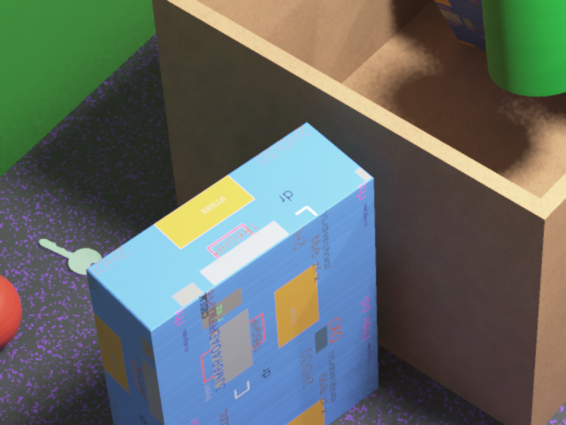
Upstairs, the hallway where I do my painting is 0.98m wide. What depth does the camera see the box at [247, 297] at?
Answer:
The camera sees the box at [247, 297] at a depth of 1.3m.
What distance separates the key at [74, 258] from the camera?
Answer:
The distance between the lens and the key at [74, 258] is 1.55m.
